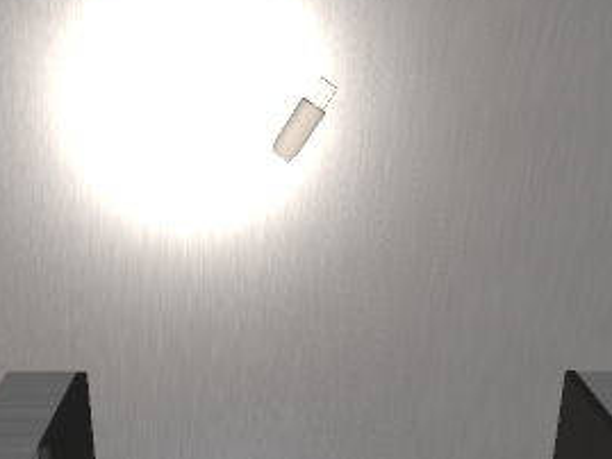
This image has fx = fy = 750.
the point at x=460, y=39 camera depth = 43.3 cm
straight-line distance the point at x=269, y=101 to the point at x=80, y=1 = 12.1 cm
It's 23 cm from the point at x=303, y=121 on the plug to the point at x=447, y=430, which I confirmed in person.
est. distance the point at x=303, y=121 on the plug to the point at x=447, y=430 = 23 cm
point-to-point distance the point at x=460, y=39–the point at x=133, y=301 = 25.3 cm
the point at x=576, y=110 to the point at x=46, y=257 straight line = 33.1 cm
